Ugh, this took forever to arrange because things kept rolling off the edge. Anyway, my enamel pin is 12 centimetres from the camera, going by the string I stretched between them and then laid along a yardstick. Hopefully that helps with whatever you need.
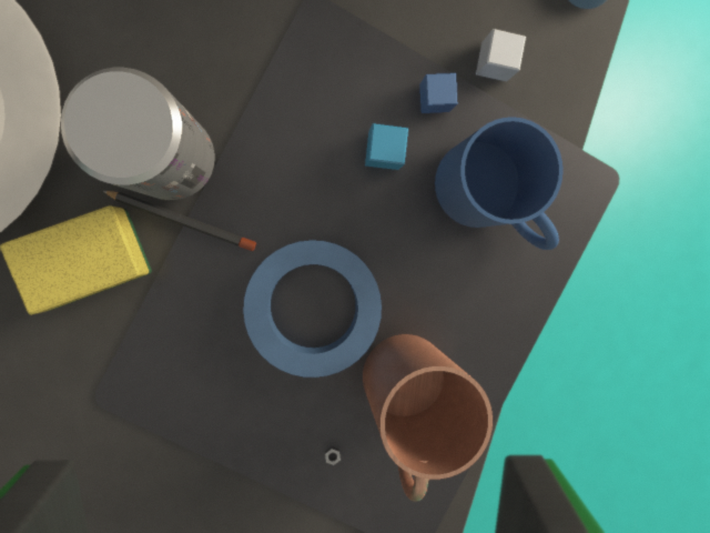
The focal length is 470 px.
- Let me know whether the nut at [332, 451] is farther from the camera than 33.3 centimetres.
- yes
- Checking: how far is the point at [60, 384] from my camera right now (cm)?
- The point at [60, 384] sits about 40.9 centimetres away.
